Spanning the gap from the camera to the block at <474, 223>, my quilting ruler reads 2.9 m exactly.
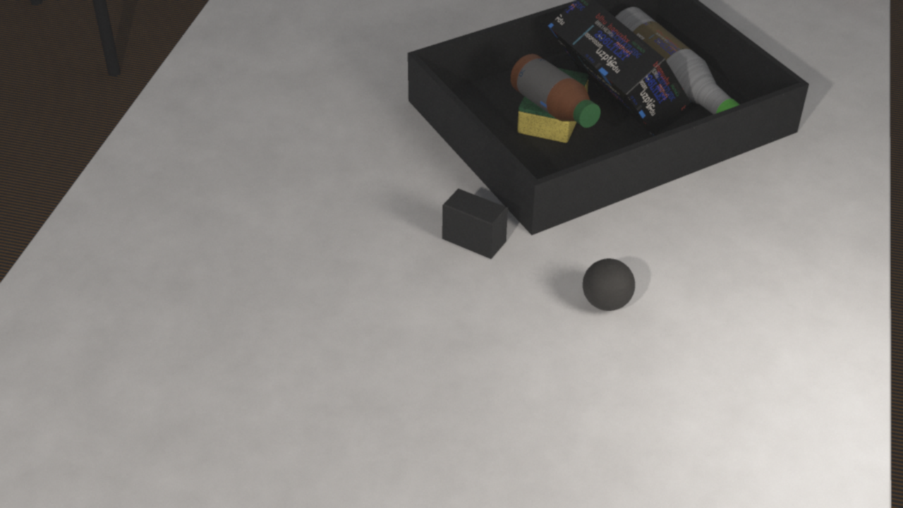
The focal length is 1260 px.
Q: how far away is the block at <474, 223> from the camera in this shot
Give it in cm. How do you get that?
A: Depth = 290.0 cm (your figure)
Answer: 290.0 cm
